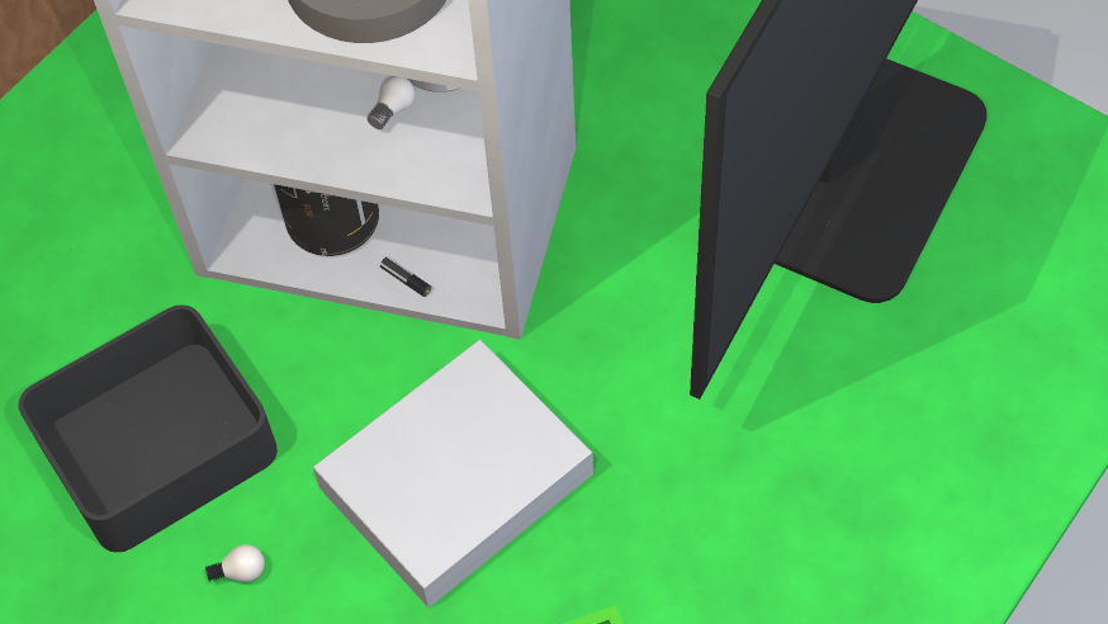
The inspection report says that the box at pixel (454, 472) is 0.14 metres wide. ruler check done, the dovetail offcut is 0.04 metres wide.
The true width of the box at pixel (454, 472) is 0.14 metres.
